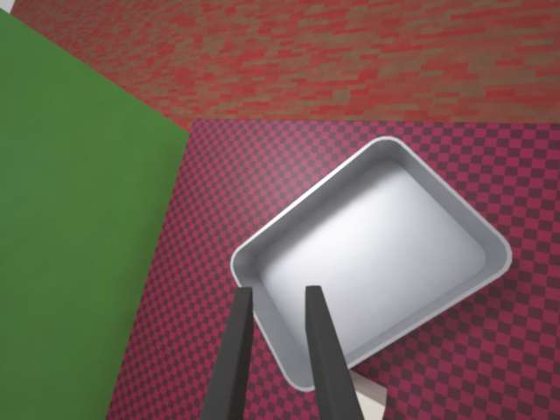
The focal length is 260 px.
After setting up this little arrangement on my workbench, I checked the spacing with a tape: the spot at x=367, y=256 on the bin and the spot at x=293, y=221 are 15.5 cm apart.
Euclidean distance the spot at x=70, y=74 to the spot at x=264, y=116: 118.1 cm.
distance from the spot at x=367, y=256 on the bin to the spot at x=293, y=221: 15.5 cm.
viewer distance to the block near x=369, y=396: 39.7 cm.
